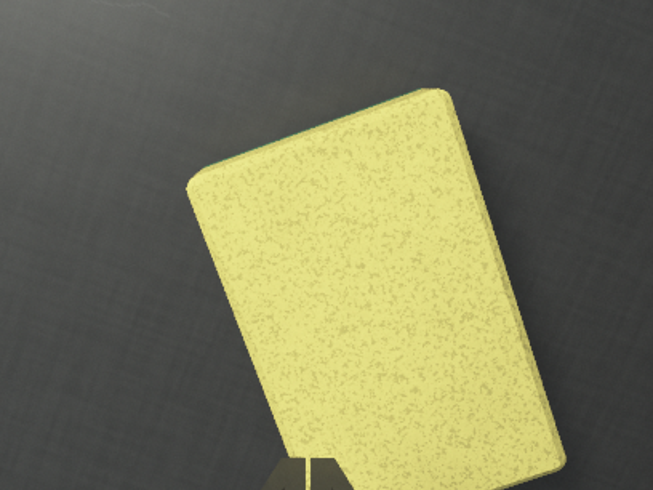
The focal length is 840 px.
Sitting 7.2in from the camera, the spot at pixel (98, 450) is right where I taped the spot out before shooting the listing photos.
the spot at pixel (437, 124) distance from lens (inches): 5.9
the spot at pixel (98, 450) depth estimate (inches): 7.2
